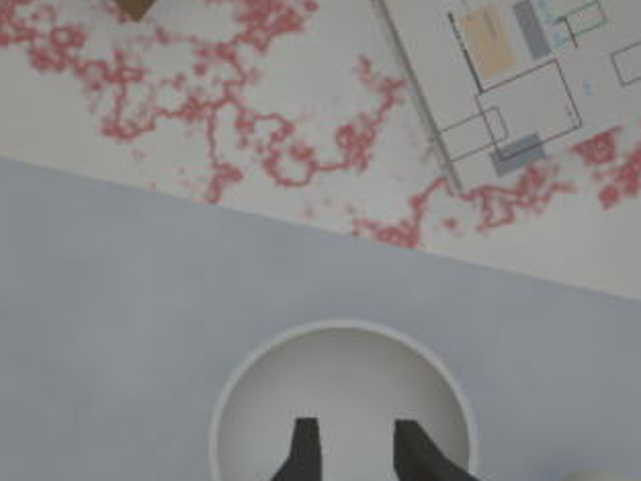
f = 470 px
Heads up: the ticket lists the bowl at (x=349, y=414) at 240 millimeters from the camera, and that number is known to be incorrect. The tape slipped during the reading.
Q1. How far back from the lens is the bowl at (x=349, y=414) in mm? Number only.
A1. 193

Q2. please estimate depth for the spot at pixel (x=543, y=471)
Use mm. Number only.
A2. 199

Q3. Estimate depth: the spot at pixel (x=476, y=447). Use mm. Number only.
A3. 169

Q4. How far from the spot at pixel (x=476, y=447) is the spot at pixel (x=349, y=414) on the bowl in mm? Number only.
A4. 50

